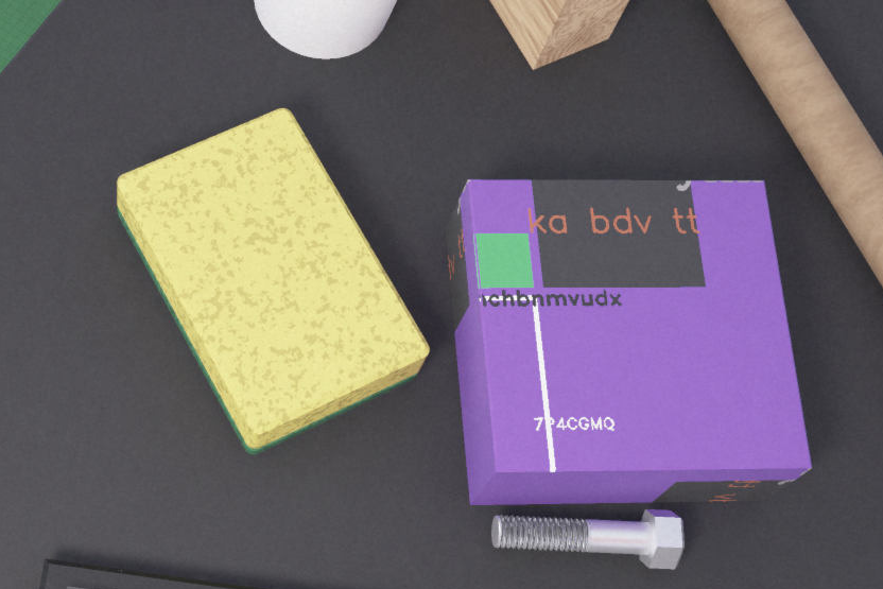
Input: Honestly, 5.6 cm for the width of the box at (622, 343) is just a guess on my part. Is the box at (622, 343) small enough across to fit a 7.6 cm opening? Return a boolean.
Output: false
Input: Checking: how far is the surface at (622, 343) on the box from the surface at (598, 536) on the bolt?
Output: 6.8 cm or so.
